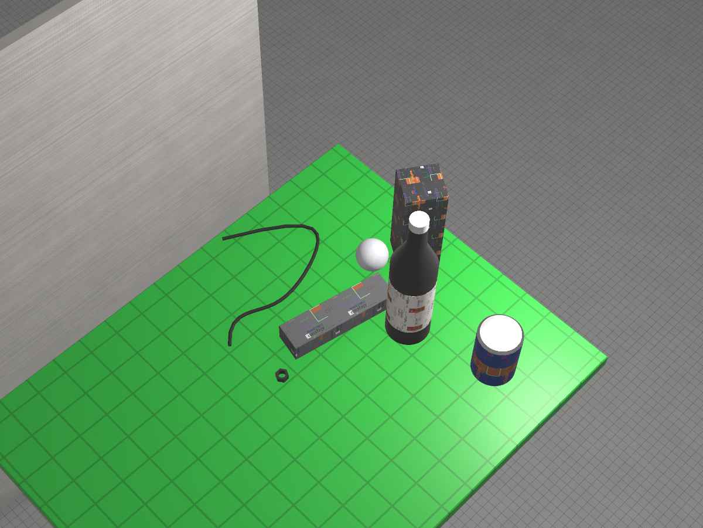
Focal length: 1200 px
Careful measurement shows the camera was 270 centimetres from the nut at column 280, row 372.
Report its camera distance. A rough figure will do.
270 centimetres
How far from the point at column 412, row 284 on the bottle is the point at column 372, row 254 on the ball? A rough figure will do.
around 28 centimetres
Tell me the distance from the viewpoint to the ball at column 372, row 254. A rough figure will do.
around 281 centimetres
